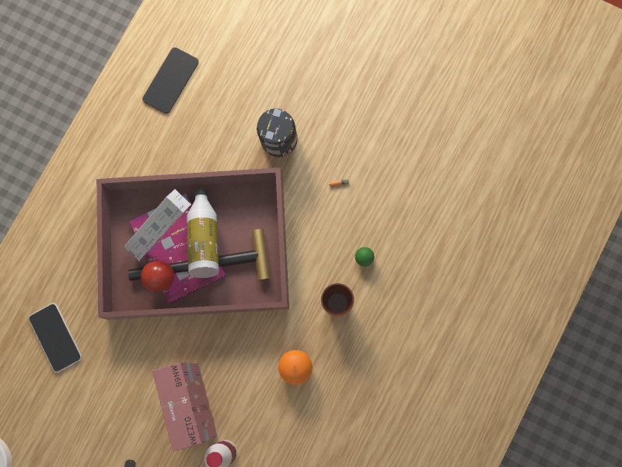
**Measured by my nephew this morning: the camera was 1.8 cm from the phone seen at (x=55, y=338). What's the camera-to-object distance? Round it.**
About 1.8 metres, going by the photo. Is 1.8 cm a typo?

